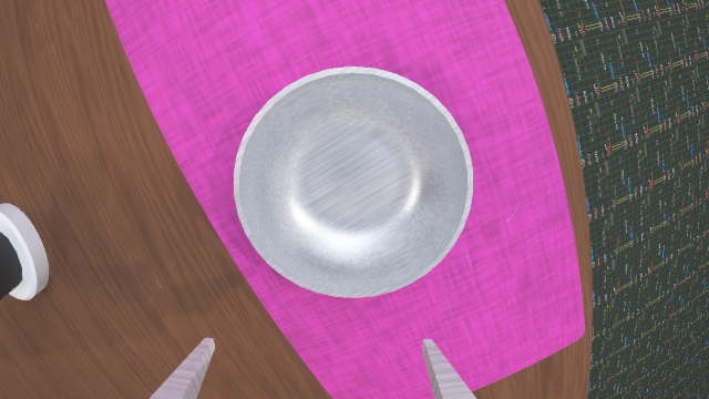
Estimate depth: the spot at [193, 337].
Roughly 25 centimeters.
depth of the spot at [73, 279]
That's 23 centimeters.
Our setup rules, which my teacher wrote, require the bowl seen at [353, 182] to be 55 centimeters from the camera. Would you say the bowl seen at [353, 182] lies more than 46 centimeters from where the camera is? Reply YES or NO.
NO
